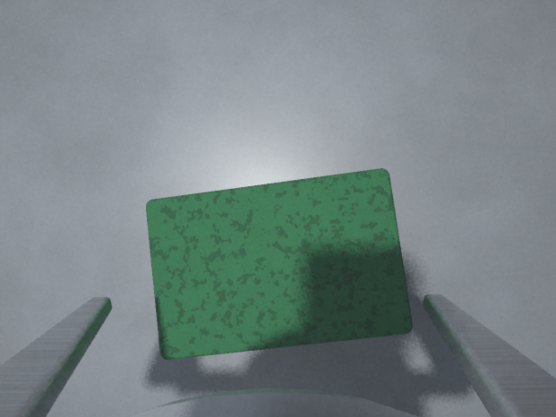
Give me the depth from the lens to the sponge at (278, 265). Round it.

15 centimeters

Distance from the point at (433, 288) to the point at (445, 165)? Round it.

7 centimeters

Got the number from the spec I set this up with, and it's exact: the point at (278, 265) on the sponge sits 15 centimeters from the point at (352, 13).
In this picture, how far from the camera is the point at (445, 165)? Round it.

19 centimeters

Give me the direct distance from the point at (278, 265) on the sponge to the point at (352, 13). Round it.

15 centimeters

